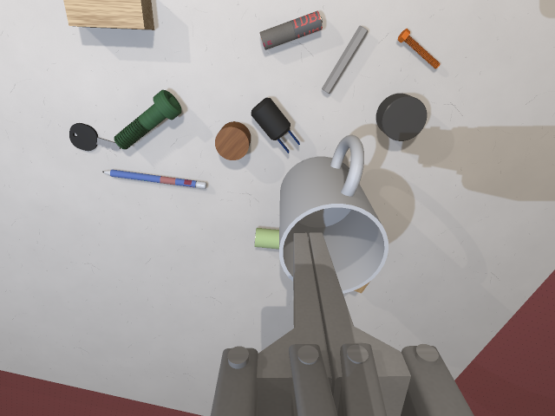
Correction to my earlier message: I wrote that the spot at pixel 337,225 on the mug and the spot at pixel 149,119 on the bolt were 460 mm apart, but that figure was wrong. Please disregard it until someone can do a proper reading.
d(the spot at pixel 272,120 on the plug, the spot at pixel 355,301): 248 mm
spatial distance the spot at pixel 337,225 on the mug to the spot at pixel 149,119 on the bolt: 211 mm
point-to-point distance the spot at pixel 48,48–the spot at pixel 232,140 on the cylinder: 178 mm
